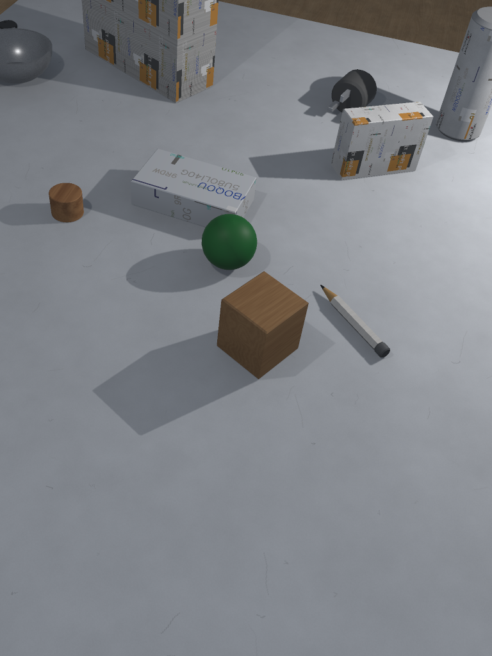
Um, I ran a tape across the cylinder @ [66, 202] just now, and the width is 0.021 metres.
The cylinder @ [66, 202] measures 0.021 metres across.
